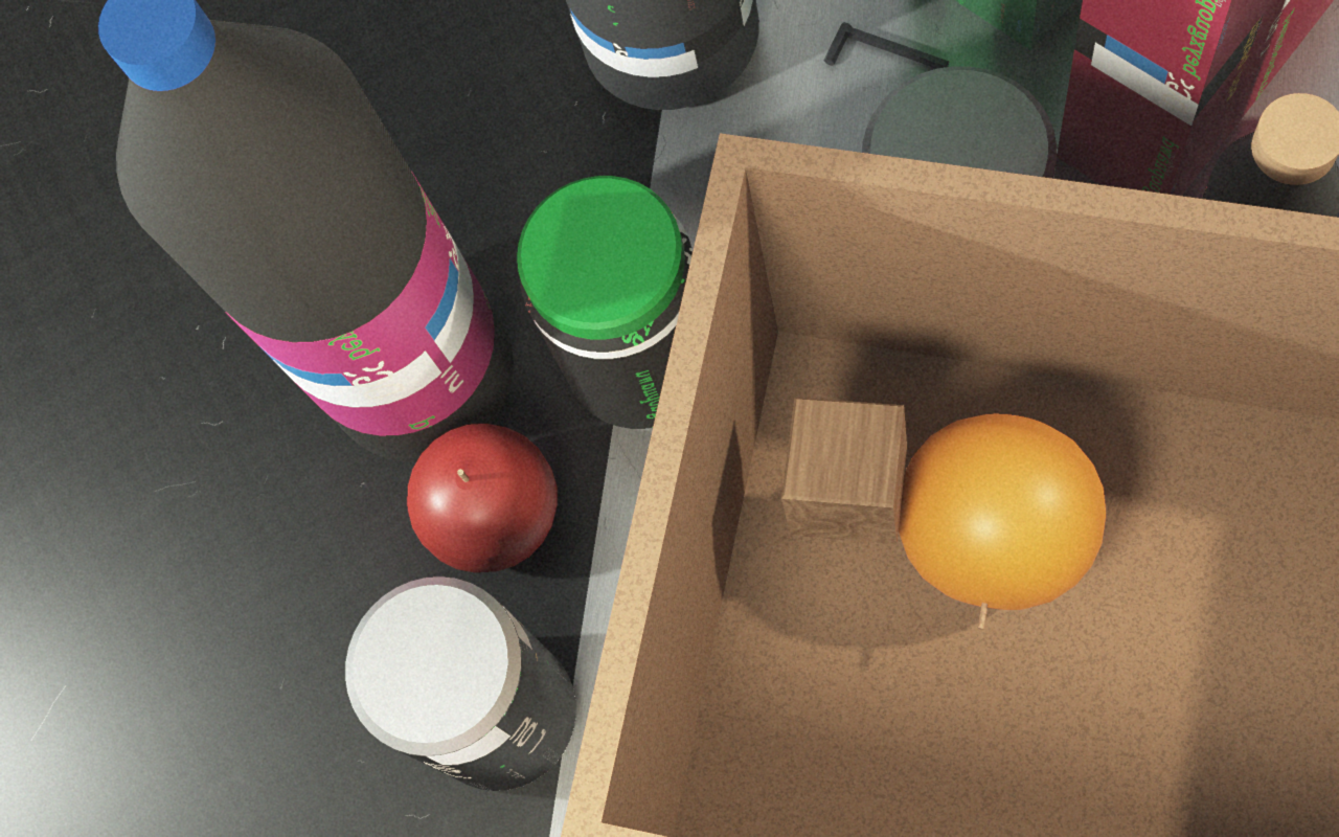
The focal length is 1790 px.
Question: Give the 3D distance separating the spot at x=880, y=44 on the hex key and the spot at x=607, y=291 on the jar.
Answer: 9.2 inches

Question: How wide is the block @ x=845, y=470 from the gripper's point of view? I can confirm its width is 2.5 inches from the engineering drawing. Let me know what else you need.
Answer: 2.5 inches

